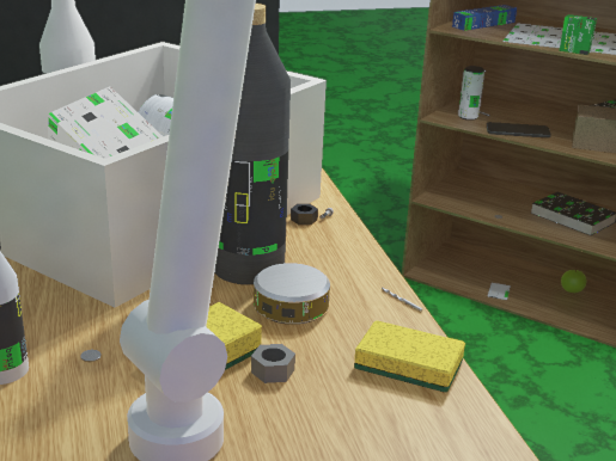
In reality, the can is 8 centimeters wide.
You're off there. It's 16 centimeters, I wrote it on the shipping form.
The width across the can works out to 16 centimeters.
